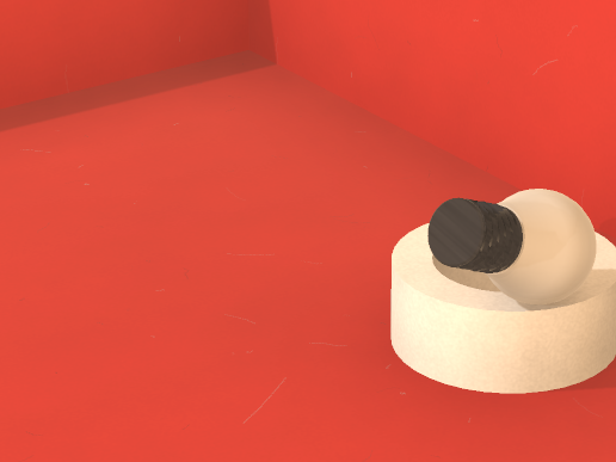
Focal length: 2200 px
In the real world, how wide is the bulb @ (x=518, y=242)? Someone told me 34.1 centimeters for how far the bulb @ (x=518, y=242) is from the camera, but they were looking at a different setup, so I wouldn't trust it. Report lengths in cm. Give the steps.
Depth ~ 44.0 cm
Opposite edges: (492, 282), (539, 188)
Size in pixels = sqrt((539 - 492)**2 + (282 - 188)**2) = 105 px
Real size = depth * size in pixels / focal length = 44.0 * 105 / 2200 = 2.1 cm
